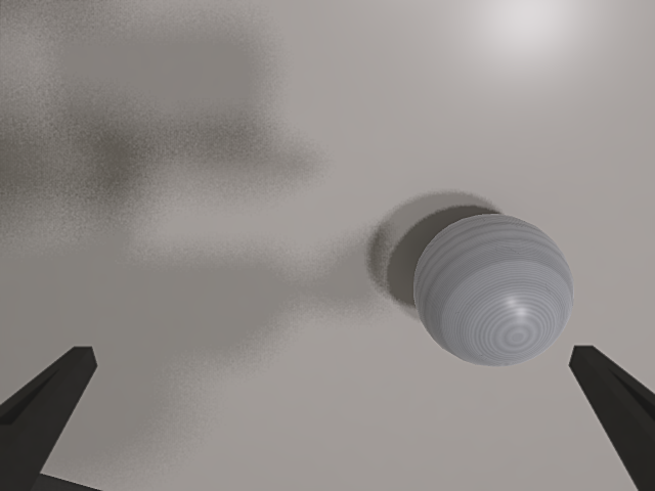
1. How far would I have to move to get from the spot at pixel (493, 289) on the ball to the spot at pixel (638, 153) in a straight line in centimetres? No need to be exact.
About 9 centimeters
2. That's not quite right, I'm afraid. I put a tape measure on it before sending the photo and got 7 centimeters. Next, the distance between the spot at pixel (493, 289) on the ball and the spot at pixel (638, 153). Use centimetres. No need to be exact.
7 centimeters
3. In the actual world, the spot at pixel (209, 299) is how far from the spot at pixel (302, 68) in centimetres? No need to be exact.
About 8 centimeters
